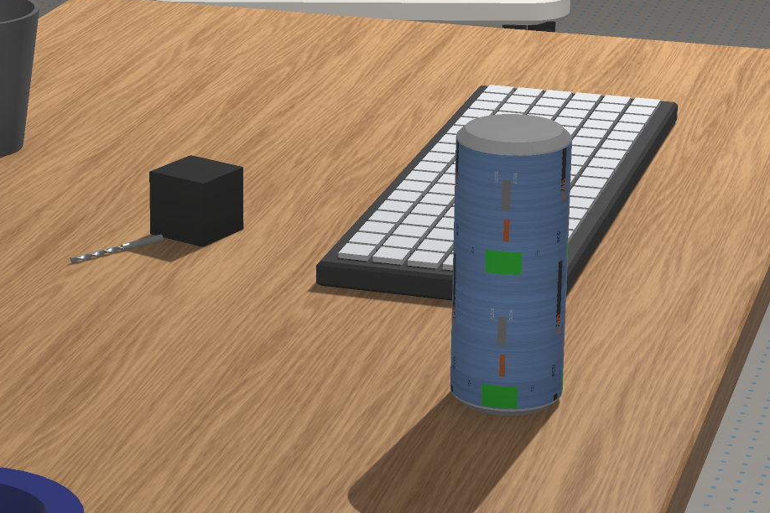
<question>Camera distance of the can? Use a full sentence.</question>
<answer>The distance from the camera to the can is 1195 mm.</answer>
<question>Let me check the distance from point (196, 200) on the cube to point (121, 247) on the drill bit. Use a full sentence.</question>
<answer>Measured in 3D, the distance from point (196, 200) on the cube to point (121, 247) on the drill bit is 49 mm.</answer>
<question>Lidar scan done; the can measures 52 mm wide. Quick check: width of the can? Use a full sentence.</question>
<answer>Measured across, the can comes to 52 mm.</answer>
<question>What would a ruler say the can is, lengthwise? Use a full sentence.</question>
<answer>The true length of the can, not its pixel size, is 140 mm.</answer>
